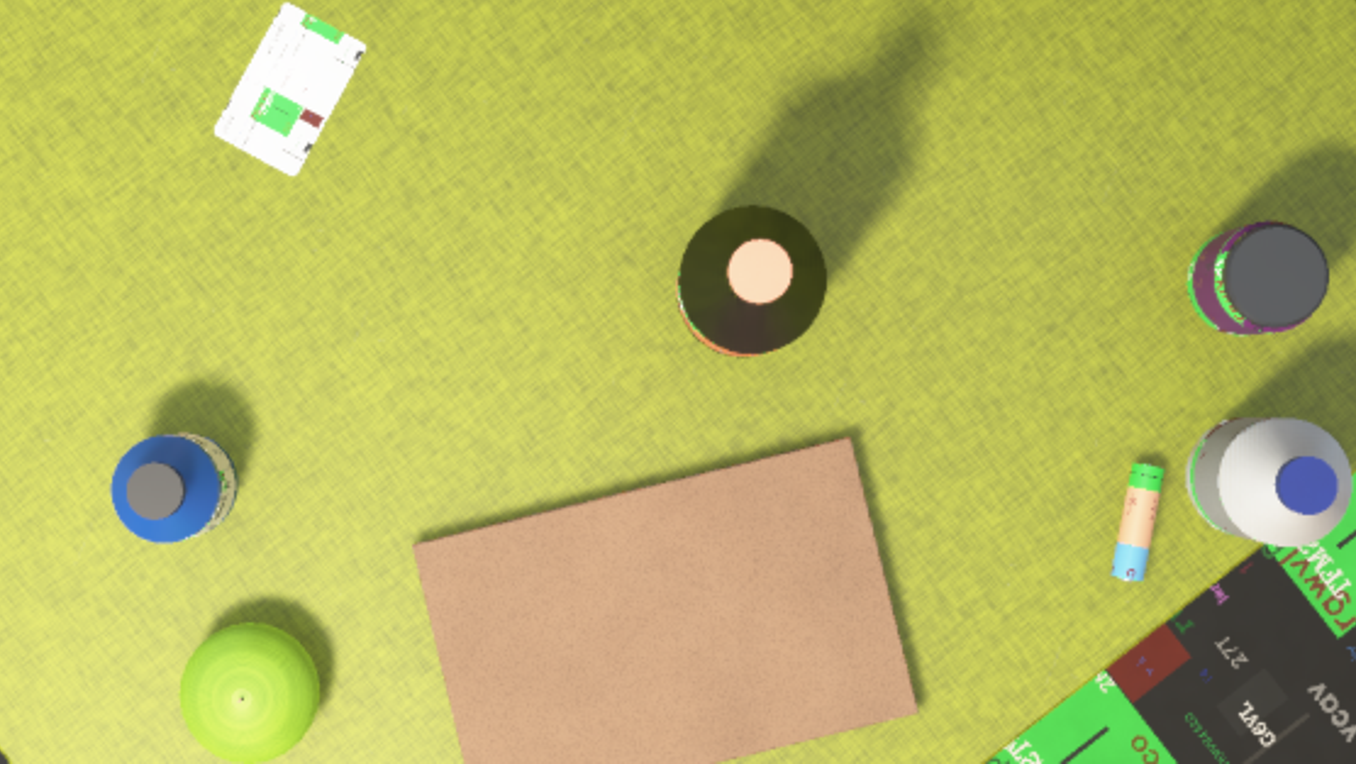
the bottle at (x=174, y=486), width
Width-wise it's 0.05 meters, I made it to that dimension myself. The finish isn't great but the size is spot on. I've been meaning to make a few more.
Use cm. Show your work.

Actual size ≈ 5.0 cm (from the question)
Answer: 5.0 cm
